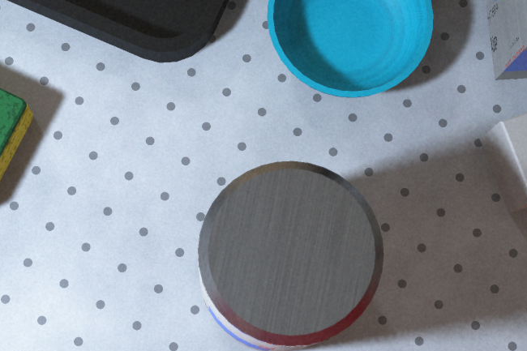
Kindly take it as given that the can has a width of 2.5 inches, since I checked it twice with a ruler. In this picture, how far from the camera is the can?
14.2 inches
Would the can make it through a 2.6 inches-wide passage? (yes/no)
Yes
